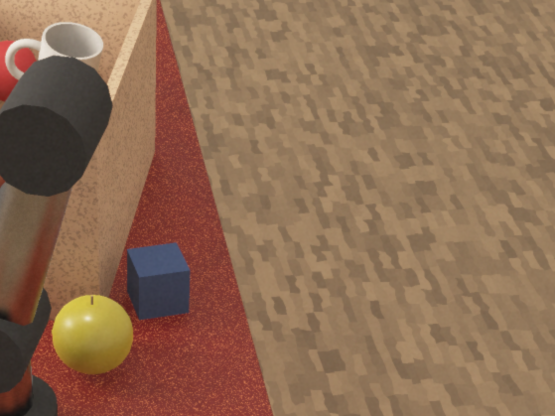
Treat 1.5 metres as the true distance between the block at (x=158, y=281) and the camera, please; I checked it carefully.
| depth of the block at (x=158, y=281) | 1.5 metres |
